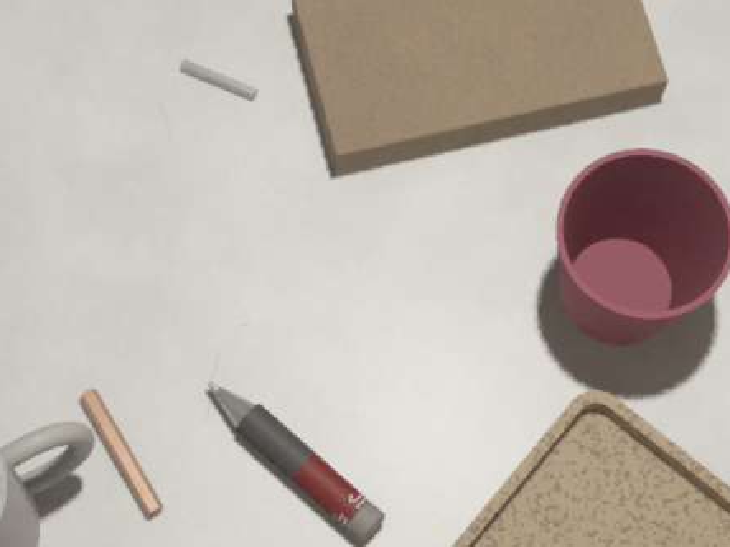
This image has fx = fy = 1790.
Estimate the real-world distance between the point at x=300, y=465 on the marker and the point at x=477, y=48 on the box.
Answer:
approximately 0.22 m
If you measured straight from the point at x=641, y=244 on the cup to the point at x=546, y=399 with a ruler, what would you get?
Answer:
approximately 0.09 m
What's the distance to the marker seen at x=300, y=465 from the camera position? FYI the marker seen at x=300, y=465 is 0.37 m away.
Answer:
0.37 m
